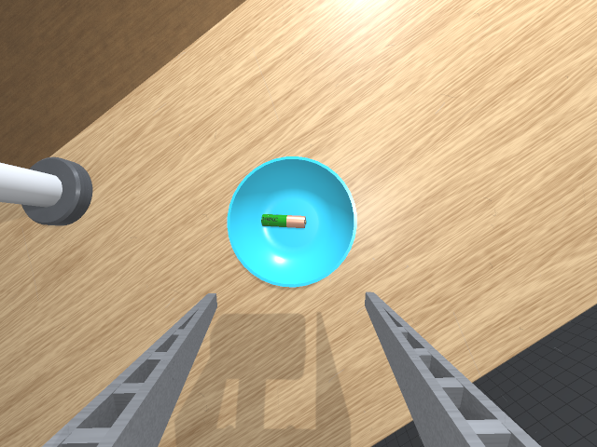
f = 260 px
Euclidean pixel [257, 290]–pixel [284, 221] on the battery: 90 millimeters
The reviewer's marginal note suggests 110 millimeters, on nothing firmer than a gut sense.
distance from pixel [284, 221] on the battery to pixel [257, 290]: 90 millimeters
